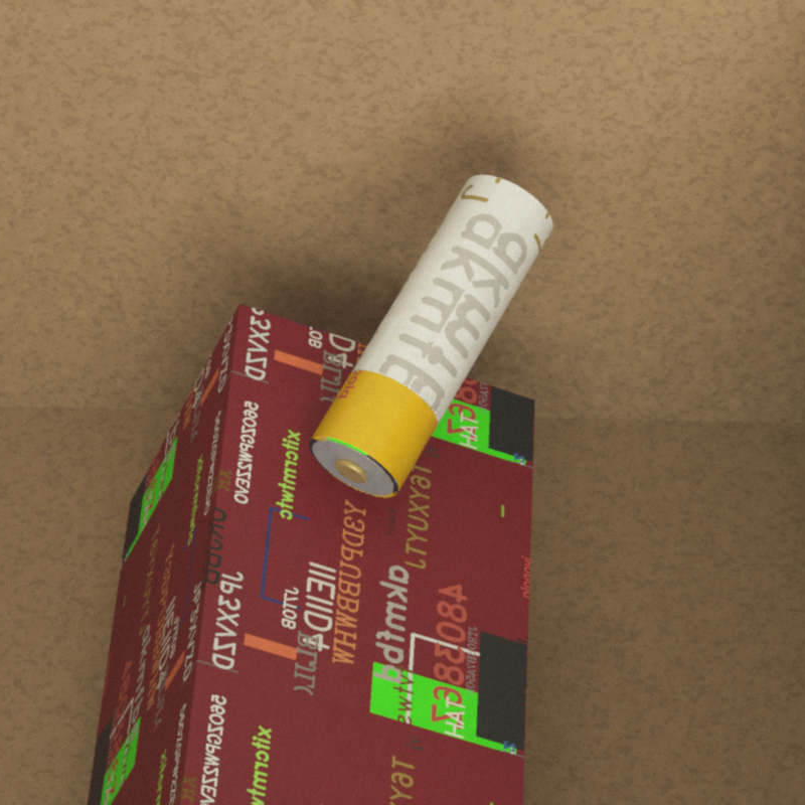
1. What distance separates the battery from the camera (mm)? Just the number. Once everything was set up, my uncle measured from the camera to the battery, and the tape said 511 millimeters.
511
